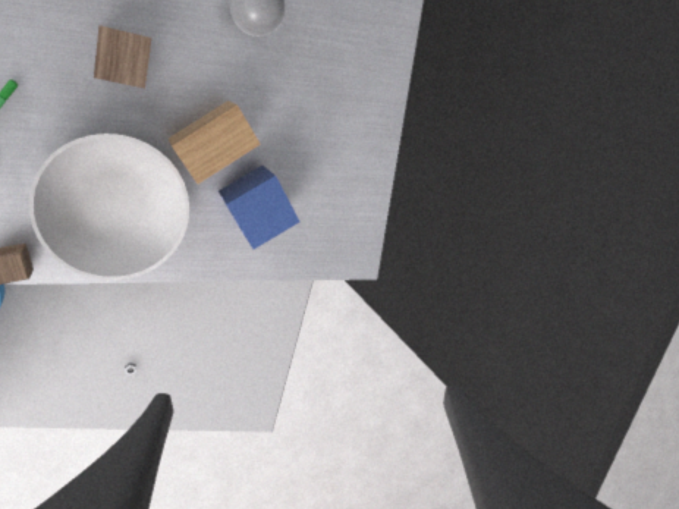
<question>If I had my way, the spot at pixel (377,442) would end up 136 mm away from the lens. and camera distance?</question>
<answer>1484 mm</answer>
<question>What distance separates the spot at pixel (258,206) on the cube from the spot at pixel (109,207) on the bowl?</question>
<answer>124 mm</answer>
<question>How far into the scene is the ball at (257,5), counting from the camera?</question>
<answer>374 mm</answer>
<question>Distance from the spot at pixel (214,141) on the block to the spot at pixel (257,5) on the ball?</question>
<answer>103 mm</answer>
